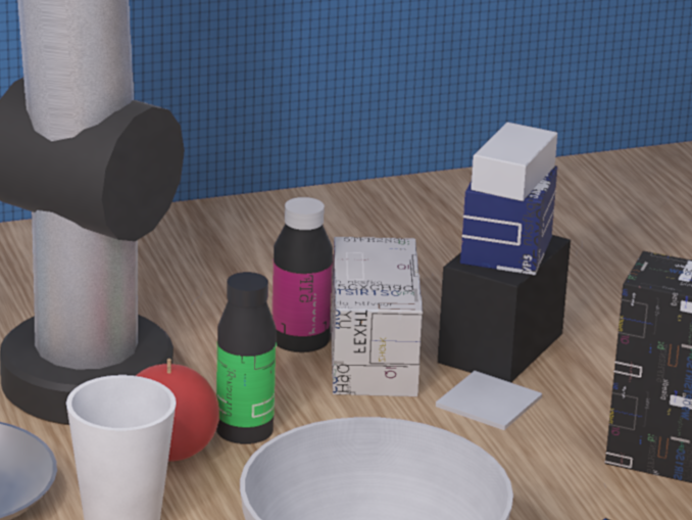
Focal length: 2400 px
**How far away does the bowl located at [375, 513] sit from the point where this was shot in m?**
Somewhere near 1.65 m.

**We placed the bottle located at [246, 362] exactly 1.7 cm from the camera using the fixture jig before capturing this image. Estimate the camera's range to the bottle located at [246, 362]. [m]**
About 1.73 m, going by the photo. Is 1.7 cm a typo?

